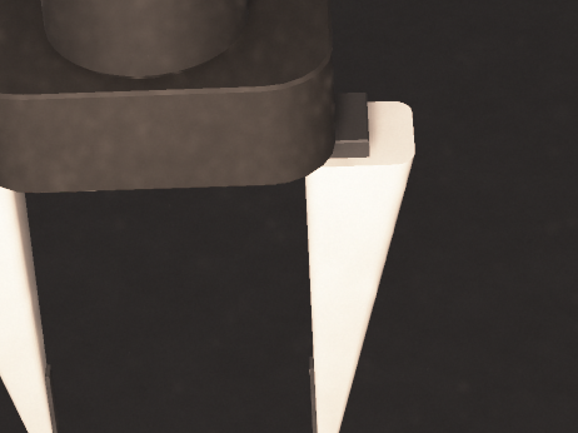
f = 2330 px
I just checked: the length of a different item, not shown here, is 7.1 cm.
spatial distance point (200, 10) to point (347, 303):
11.6 cm
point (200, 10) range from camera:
58.3 cm
